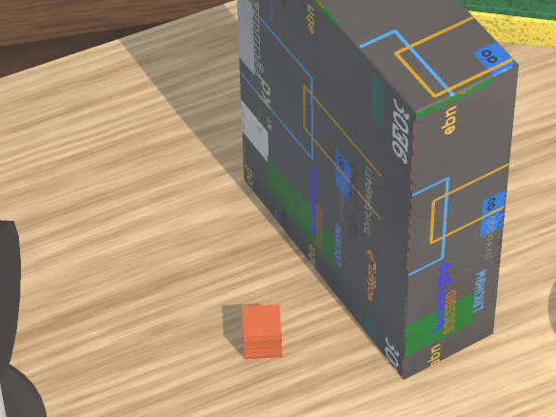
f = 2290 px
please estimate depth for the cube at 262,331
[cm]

I'd say 126 cm.

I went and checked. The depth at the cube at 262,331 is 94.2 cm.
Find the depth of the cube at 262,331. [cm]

You said it's 94.2 cm.

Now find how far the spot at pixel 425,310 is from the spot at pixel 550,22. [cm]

It comes to 19.6 cm.

